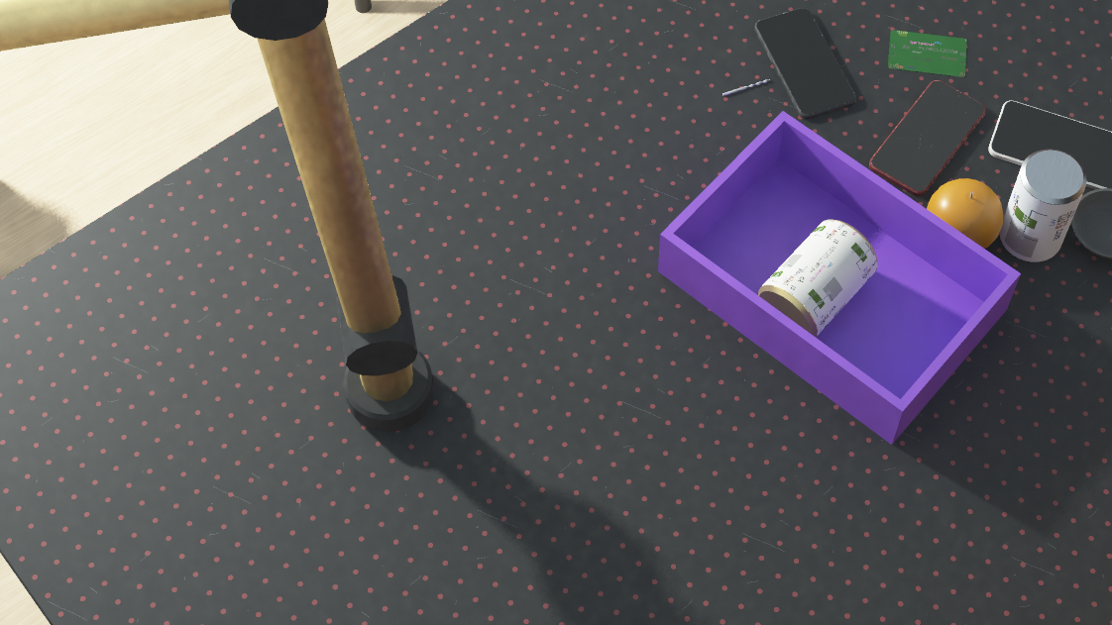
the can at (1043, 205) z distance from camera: 185 centimetres.
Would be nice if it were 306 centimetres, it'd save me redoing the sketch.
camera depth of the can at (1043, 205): 185 centimetres.
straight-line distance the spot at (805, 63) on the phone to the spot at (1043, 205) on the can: 34 centimetres.
